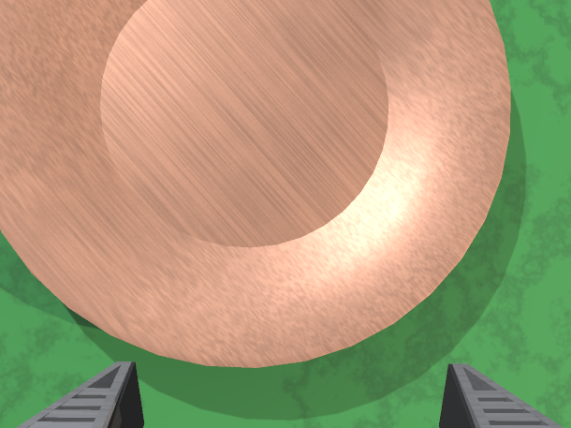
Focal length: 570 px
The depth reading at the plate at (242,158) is 24.2 cm.
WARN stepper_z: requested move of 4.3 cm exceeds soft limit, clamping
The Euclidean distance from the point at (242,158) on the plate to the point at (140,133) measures 4.4 cm.
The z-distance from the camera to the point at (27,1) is 22.5 cm.
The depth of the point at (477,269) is 25.2 cm.
